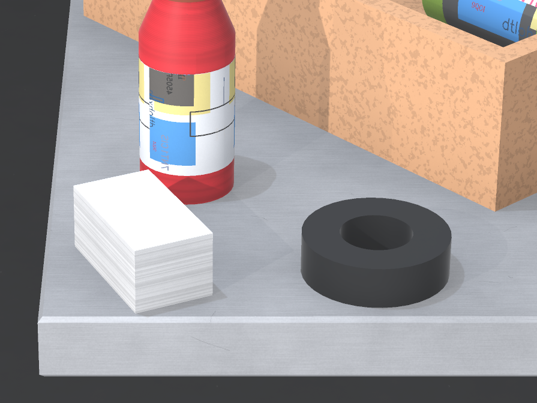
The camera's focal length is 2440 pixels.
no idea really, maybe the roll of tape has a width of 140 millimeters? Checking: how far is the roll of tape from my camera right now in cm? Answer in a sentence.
The distance between the lens and the roll of tape is 104.9cm.
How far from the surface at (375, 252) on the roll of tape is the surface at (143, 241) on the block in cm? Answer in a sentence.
The direct distance between the surface at (143, 241) on the block and the surface at (375, 252) on the roll of tape works out to 10.1cm.
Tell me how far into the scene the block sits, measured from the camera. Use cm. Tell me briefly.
The camera depth at the block is 103.5cm.
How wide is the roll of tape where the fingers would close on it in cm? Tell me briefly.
The roll of tape measures 6.4cm across.
